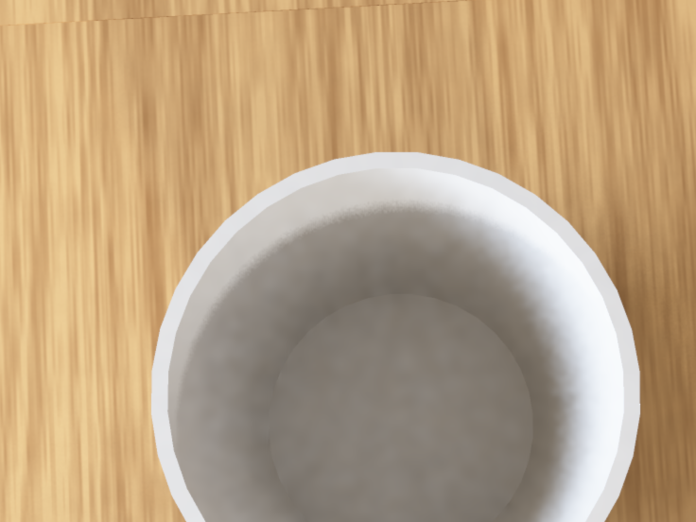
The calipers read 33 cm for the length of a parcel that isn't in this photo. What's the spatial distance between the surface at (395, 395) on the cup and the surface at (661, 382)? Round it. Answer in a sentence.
A string stretched from the surface at (395, 395) on the cup to the surface at (661, 382) would measure 6 cm.
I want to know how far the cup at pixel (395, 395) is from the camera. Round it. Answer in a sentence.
Relative to the camera, the cup at pixel (395, 395) sits at a depth of 50 cm.
